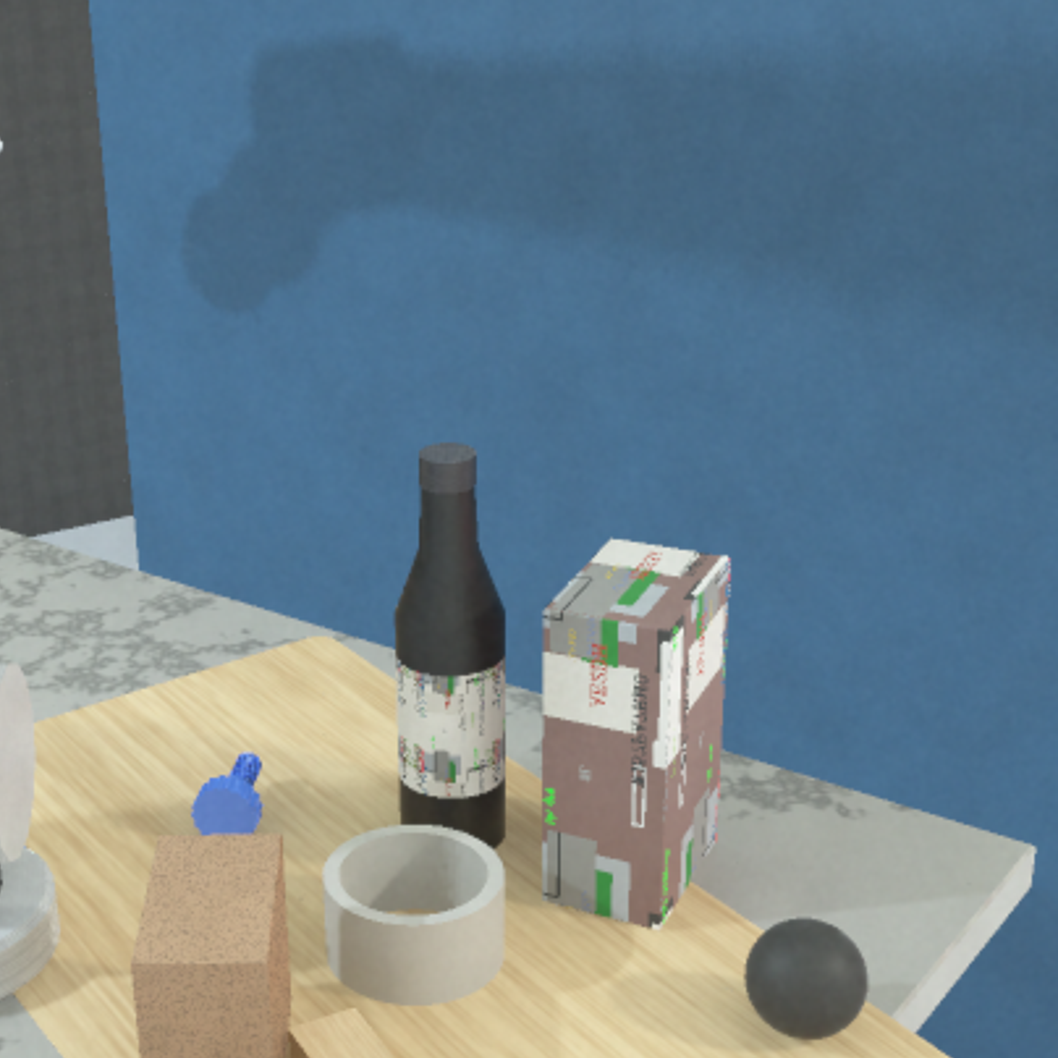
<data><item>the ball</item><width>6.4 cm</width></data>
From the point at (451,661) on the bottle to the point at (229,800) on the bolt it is 18.2 cm.
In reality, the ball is 6.4 cm wide.
